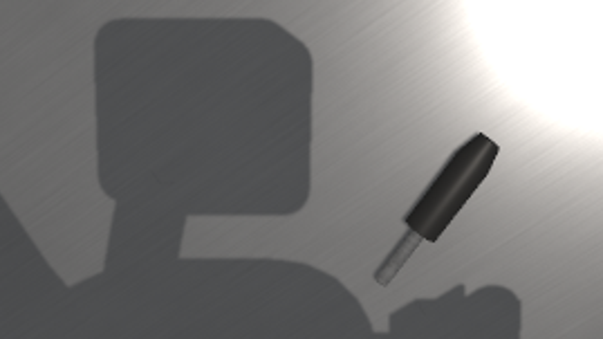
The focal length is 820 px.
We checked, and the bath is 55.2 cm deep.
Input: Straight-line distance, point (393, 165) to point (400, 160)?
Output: around 0.2 cm
